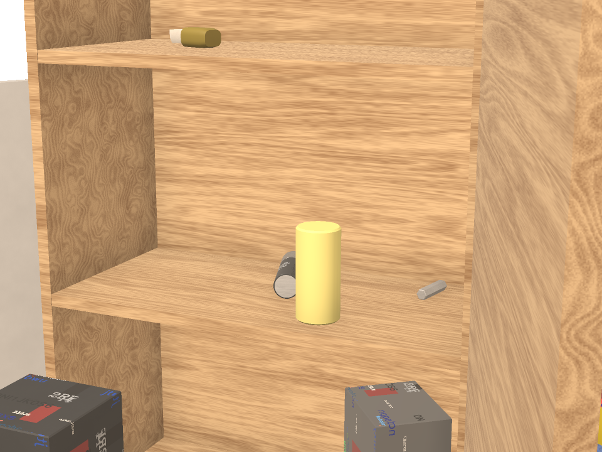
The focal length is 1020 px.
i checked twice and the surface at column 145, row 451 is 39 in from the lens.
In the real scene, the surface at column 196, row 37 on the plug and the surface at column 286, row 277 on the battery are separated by 8 in, point to point.
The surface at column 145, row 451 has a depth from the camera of 39 in.
